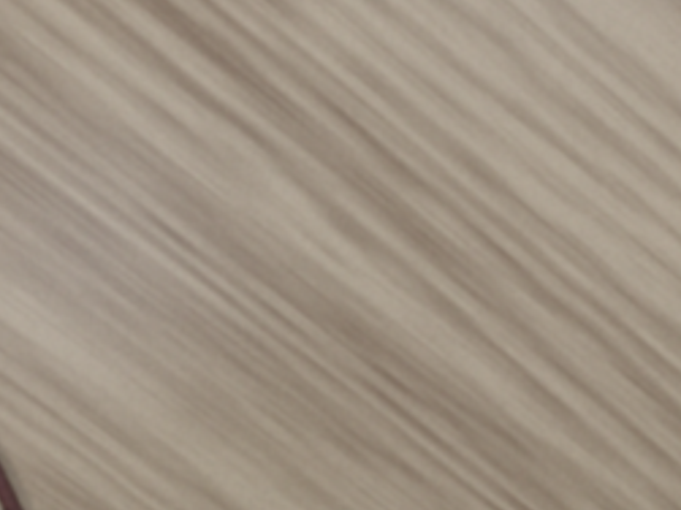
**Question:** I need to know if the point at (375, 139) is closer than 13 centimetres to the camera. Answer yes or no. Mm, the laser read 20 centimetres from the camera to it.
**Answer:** No

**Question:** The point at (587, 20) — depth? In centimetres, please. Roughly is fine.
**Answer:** 21

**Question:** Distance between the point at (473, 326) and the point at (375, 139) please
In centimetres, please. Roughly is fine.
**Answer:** 5

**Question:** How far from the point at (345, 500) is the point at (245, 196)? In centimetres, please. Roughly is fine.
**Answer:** 8

